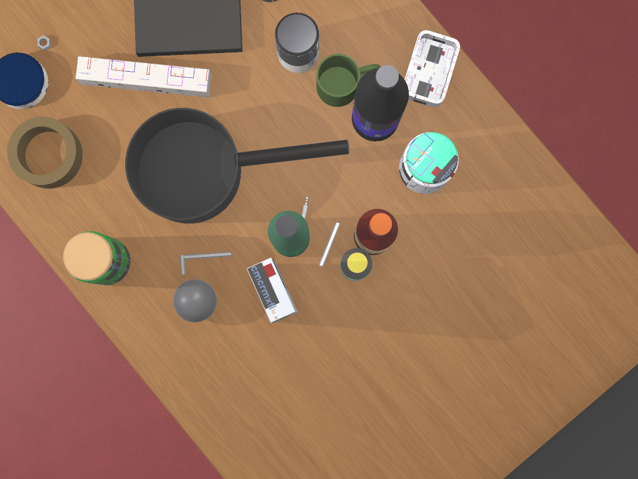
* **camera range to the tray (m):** 1.74
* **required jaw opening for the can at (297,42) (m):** 0.06
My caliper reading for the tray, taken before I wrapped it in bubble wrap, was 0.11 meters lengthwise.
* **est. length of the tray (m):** 0.11
